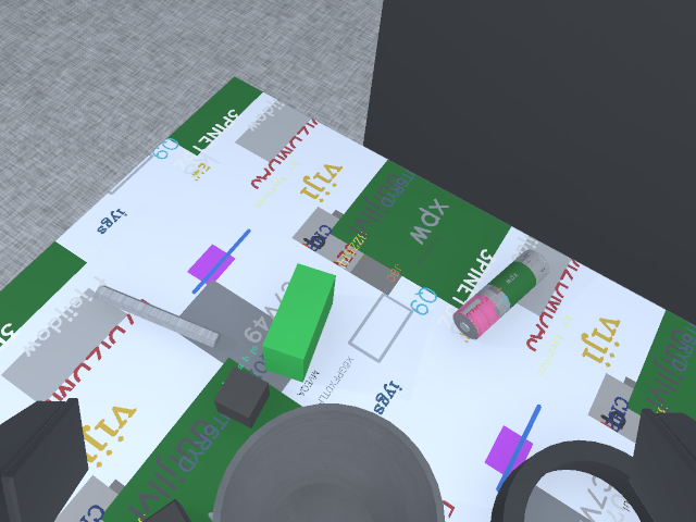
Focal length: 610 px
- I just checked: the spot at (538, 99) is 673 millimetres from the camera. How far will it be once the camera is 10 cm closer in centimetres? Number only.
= 57.3
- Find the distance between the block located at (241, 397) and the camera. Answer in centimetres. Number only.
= 33.3
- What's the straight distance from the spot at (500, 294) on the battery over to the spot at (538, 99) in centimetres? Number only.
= 37.3
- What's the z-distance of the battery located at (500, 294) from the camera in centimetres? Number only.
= 37.8
